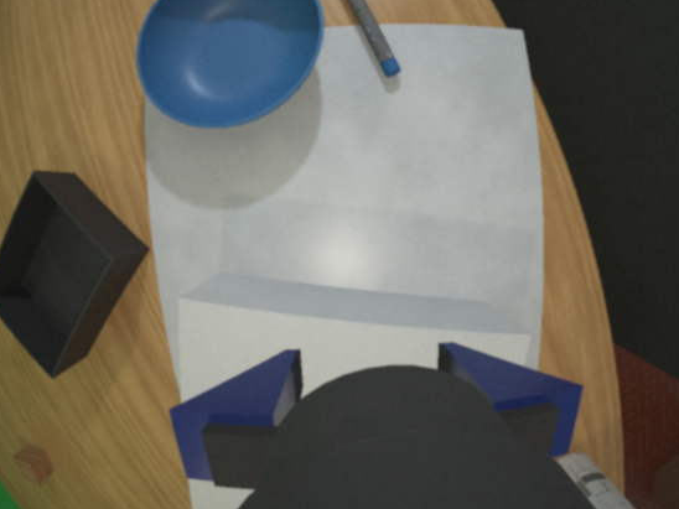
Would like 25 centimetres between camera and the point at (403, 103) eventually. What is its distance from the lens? 27 centimetres
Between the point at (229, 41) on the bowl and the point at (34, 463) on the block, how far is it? 49.4 centimetres
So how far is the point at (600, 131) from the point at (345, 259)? 50.7 centimetres
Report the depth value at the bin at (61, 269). 29 centimetres
